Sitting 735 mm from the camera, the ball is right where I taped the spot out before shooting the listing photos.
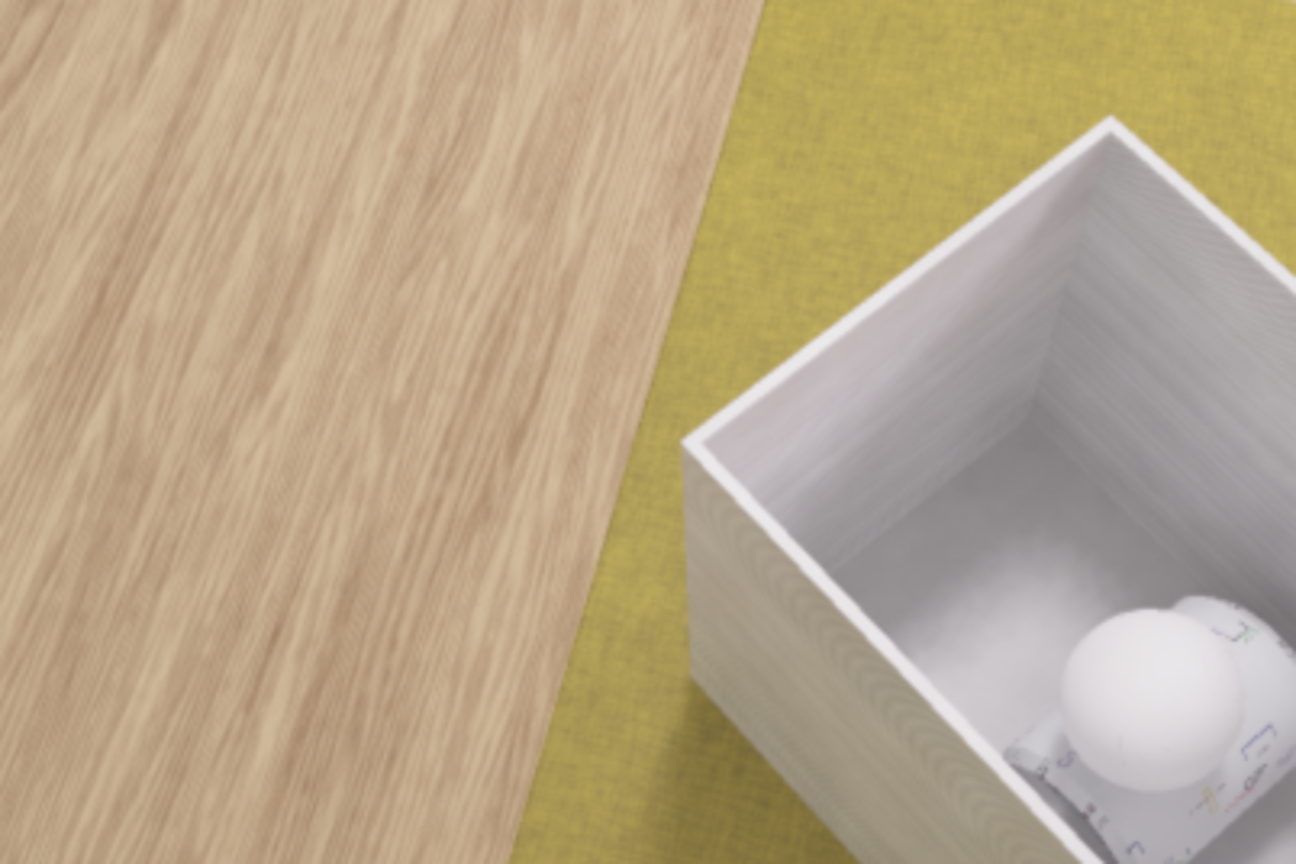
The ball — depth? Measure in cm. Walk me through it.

Distance = 73.5 cm, as given
There's nothing to calculate: the depth is 73.5 cm.
